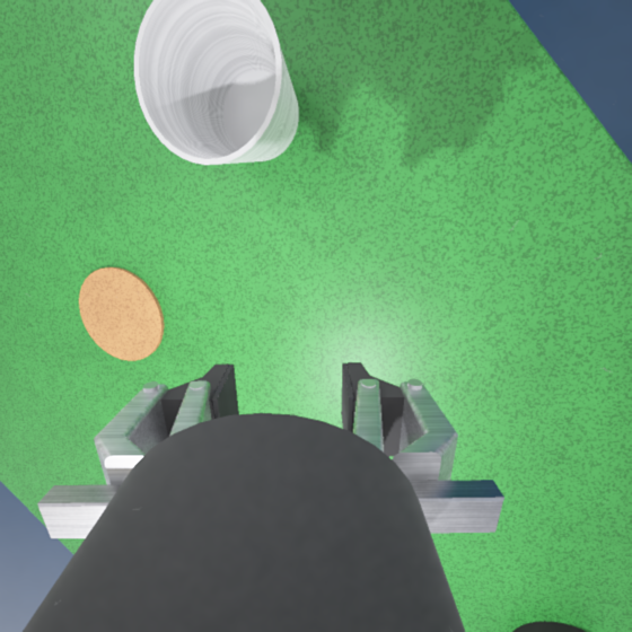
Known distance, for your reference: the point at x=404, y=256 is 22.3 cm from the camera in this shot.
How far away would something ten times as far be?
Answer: 223 cm.
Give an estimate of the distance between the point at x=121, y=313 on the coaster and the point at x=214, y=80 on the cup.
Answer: Approximately 20.4 cm.
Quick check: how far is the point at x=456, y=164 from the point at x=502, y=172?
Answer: Approximately 2.7 cm.
